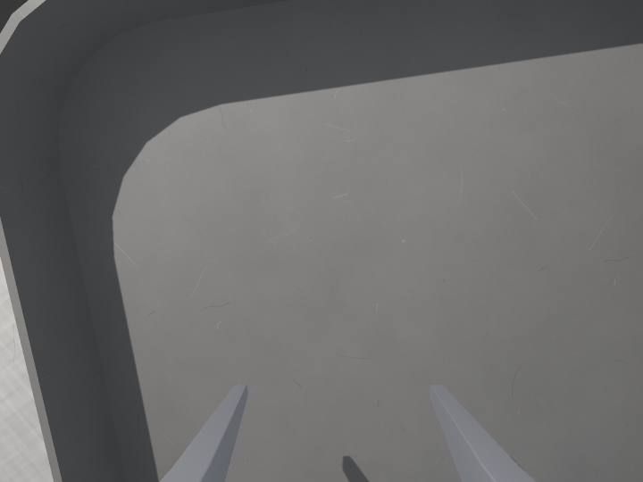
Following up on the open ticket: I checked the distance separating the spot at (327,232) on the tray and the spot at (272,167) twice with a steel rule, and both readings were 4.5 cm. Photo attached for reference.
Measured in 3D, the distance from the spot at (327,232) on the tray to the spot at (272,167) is 4.5 cm.
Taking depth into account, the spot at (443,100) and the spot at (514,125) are 3.9 cm apart.
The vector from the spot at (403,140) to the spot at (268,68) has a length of 7.8 cm.
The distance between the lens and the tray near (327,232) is 20.7 cm.
